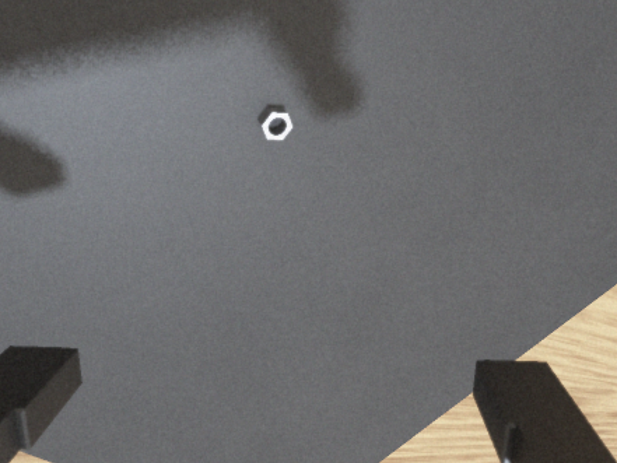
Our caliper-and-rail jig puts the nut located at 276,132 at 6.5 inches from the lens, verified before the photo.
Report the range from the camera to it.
6.5 inches
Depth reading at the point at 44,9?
approximately 5 inches
